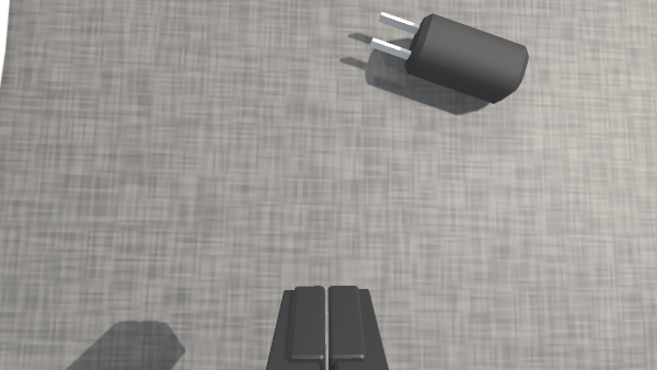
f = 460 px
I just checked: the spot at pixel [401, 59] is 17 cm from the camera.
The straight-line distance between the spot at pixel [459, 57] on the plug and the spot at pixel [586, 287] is 10 cm.
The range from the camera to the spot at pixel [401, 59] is 17 cm.
